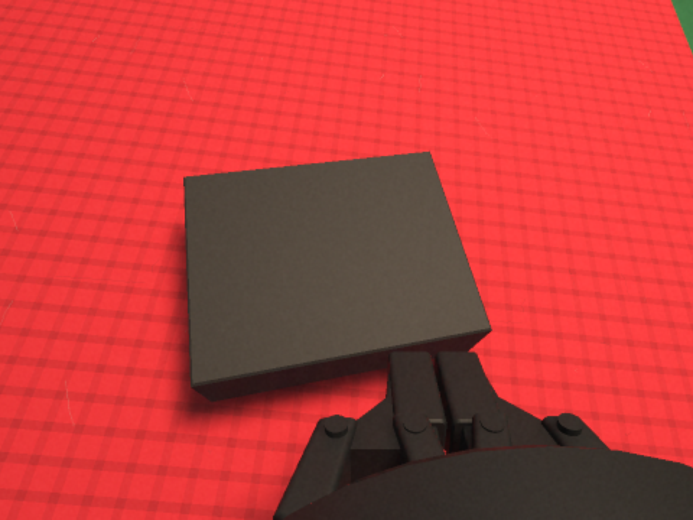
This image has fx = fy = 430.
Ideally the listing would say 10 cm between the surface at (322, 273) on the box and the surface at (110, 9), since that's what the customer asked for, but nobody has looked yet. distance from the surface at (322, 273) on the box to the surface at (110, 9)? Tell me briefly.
It's about 22 cm.
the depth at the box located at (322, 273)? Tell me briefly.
I'd estimate 15 cm.
